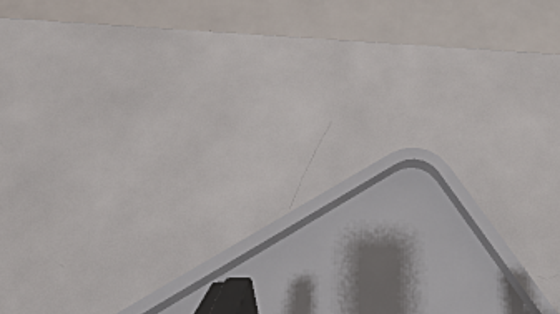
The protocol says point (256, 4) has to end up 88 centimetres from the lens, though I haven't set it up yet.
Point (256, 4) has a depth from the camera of 118 centimetres.
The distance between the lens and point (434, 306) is 23 centimetres.
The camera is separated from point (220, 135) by 29 centimetres.
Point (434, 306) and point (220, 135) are 15 centimetres apart.
